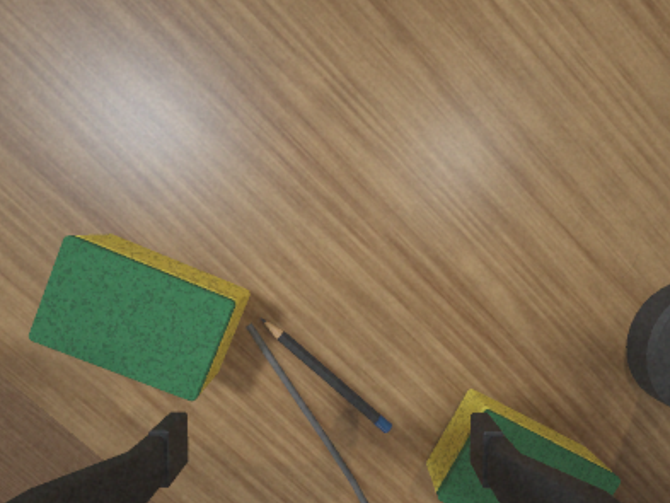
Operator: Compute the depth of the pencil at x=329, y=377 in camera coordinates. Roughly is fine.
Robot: About 9 inches from the camera.
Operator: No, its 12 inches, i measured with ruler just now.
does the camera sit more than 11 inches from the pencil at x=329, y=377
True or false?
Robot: true
